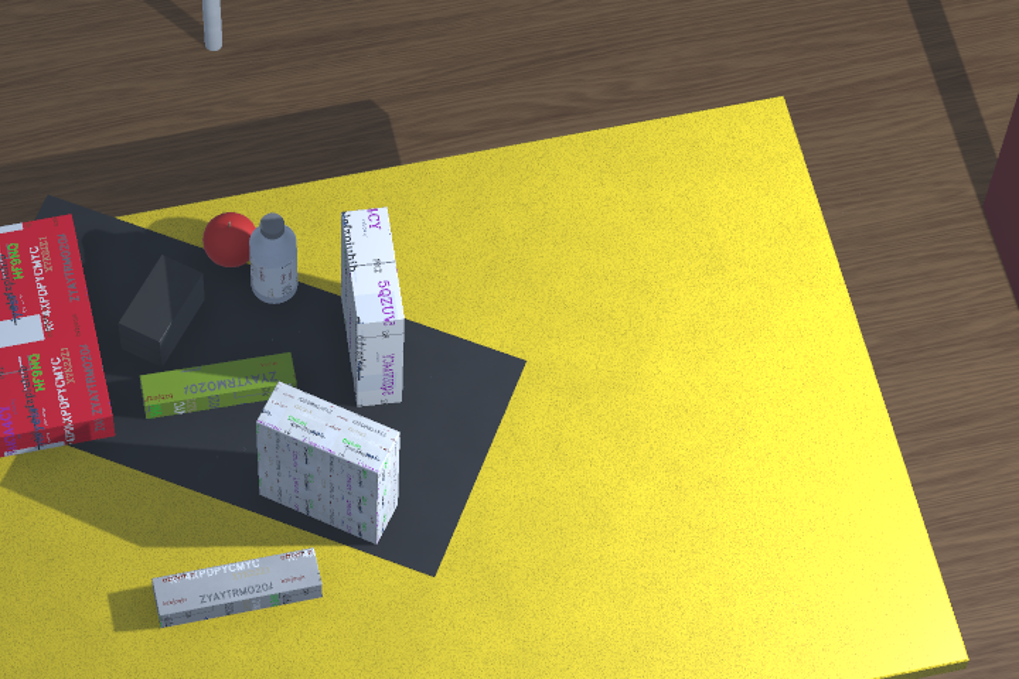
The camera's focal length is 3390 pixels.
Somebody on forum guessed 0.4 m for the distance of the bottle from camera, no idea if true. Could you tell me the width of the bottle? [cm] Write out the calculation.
Distance from the camera ≈ 413.5 cm
Edge pixels: (251, 258), (296, 258)
Size in the image = 296 − 251 = 45 px
Physical size = distance from the camera × size in the image ÷ focal length = 413.5 × 45 ÷ 3390 = 5.5 cm
